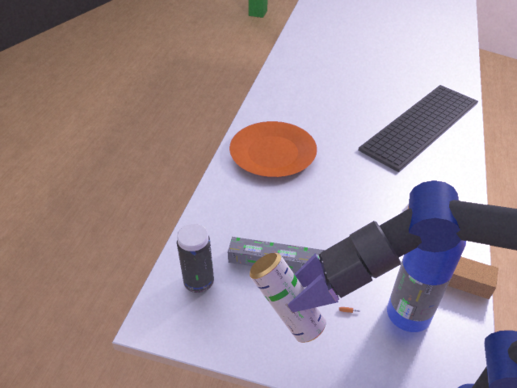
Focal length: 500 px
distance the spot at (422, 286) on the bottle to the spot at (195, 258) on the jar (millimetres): 411
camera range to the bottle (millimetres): 863
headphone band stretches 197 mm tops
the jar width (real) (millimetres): 62
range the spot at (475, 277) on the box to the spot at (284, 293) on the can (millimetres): 508
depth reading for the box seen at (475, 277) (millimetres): 1004
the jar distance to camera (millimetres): 941
